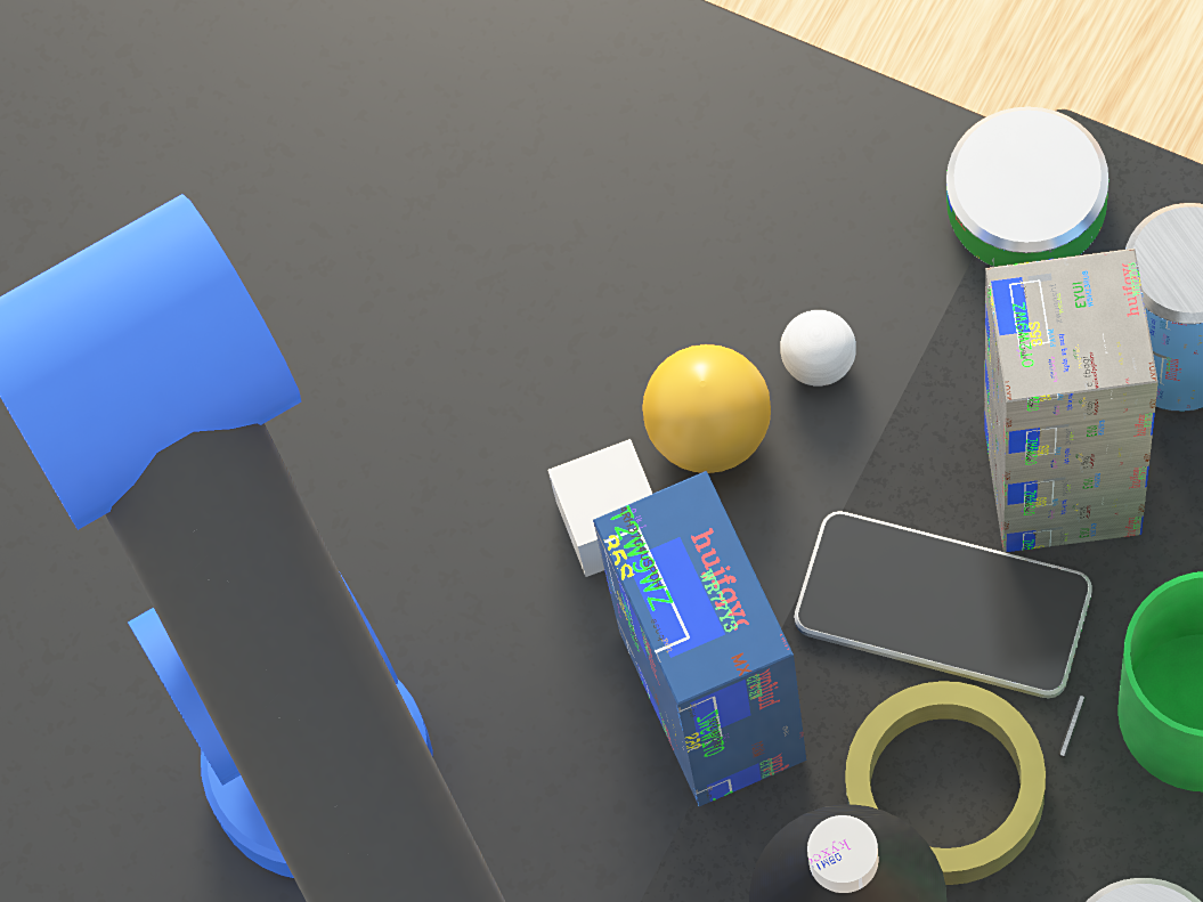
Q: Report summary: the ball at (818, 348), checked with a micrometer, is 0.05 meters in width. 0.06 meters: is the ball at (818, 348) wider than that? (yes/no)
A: no
